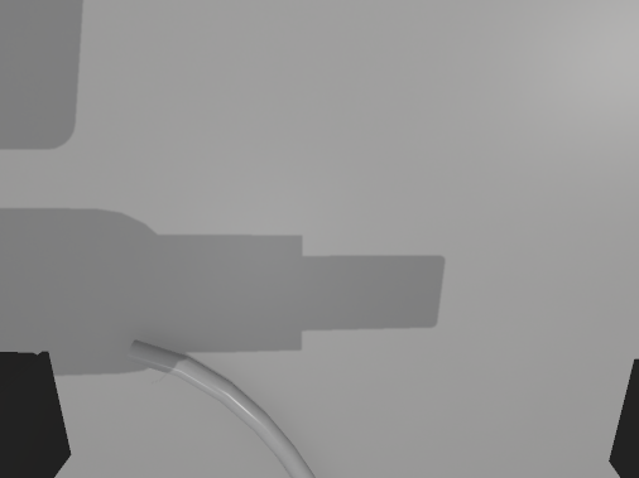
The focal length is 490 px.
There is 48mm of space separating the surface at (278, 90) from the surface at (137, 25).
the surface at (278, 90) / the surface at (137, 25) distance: 48mm
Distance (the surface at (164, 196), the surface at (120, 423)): 108mm
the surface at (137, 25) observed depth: 161mm
